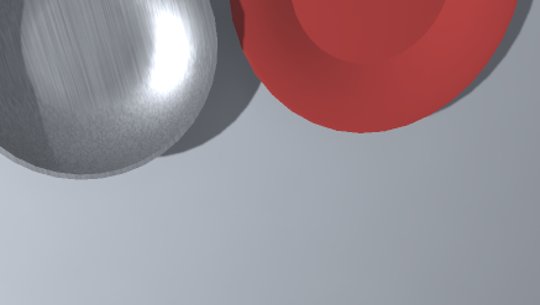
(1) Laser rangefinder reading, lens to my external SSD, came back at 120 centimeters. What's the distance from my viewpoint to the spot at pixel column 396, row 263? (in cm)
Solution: 46.6cm
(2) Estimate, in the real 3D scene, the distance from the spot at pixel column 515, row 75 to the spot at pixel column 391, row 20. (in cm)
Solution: 11.4cm
